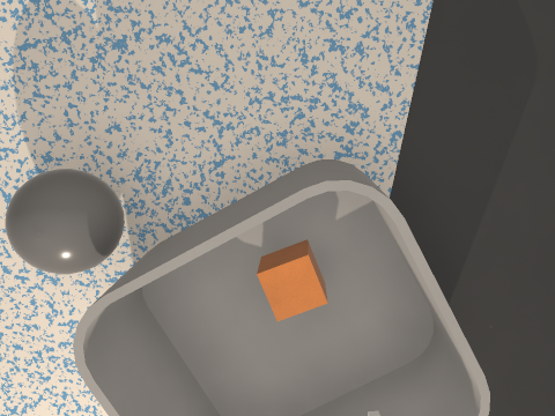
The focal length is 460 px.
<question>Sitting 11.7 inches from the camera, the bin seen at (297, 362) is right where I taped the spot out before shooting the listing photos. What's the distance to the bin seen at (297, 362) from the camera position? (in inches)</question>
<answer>11.7</answer>
